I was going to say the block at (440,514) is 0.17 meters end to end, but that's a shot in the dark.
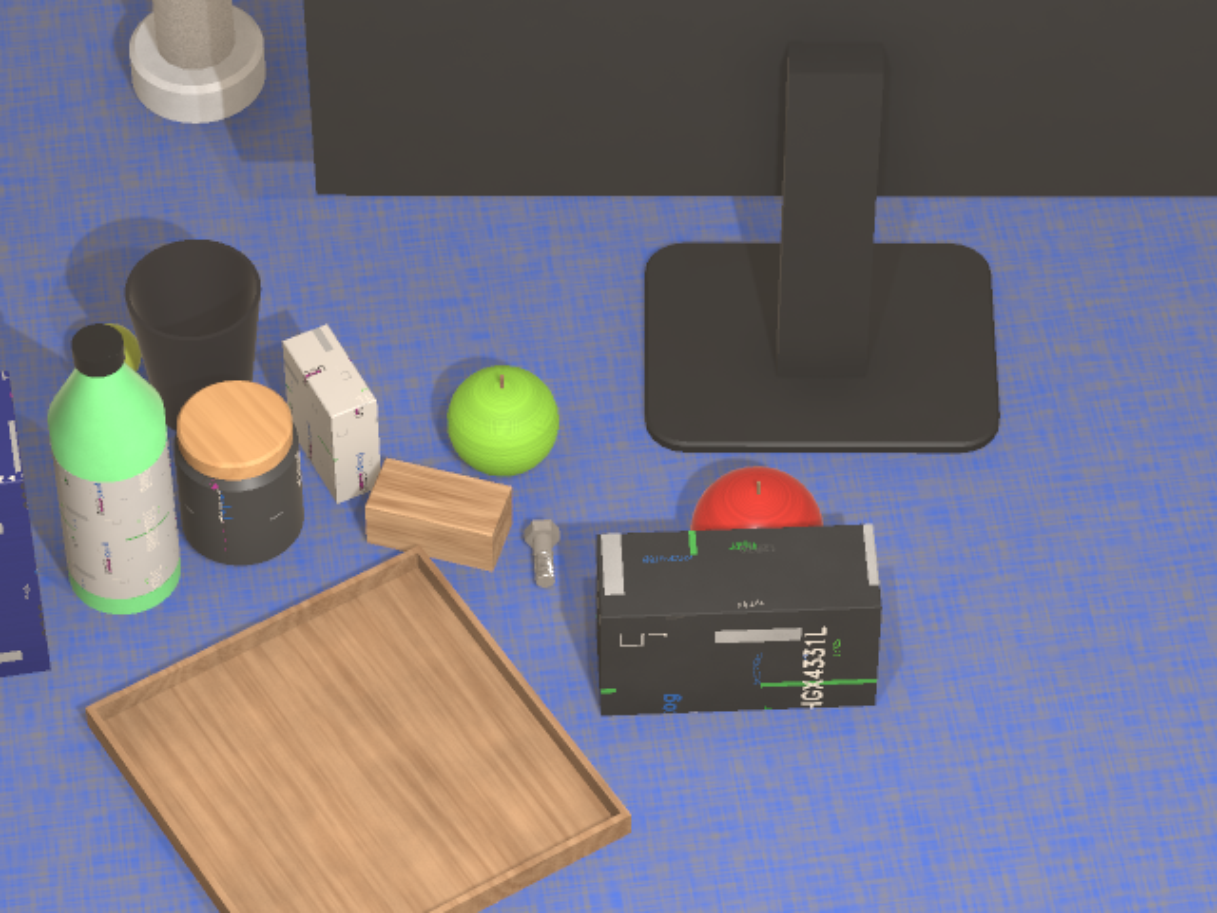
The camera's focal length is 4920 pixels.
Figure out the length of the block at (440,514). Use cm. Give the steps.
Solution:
Depth ~ 297.2 cm
Edges: (369, 498), (508, 530)
Size in pixels = sqrt((508 - 369)**2 + (530 - 498)**2) = 143 px
True size = depth * size in pixels / focal length = 297.2 * 143 / 4920 = 8.6 cm
